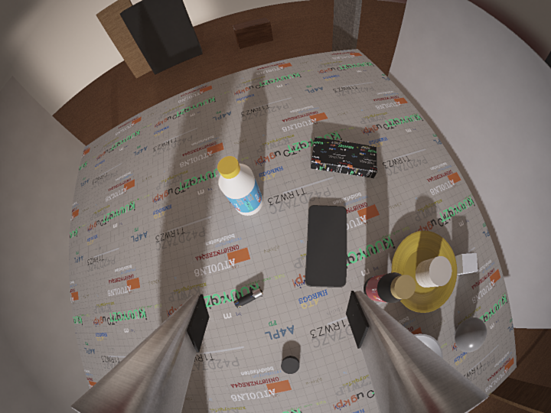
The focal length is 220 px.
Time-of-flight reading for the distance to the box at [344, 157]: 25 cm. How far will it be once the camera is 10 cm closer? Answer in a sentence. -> It works out to 15 cm.
